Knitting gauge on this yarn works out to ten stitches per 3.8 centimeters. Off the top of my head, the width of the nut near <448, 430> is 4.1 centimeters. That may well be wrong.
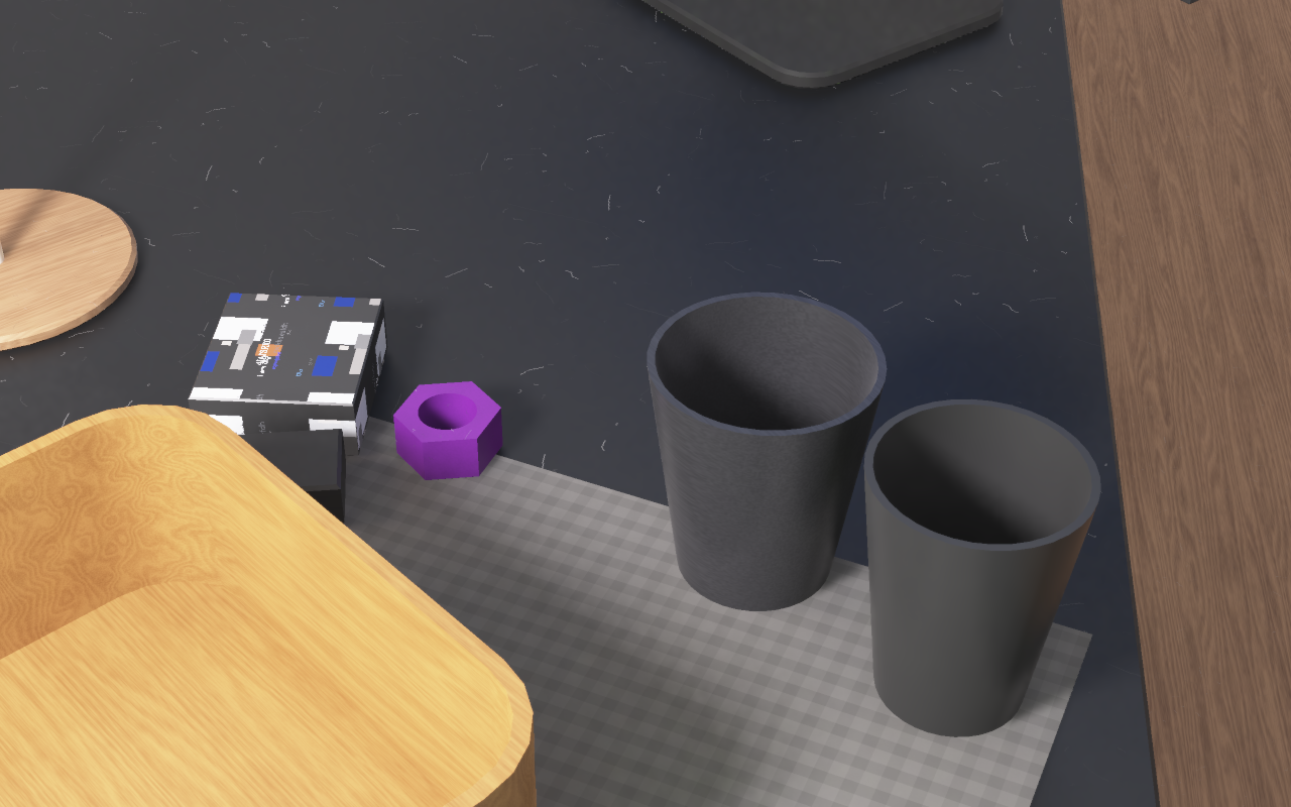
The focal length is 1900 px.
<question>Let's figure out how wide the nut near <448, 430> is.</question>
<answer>approx. 4.3 centimeters</answer>
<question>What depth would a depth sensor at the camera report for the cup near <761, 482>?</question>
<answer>approx. 67 centimeters</answer>
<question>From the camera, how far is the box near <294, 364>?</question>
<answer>approx. 79.6 centimeters</answer>
